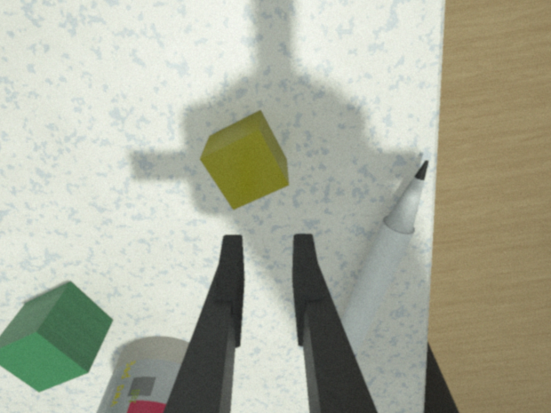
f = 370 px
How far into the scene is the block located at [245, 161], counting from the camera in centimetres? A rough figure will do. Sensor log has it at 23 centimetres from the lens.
23 centimetres

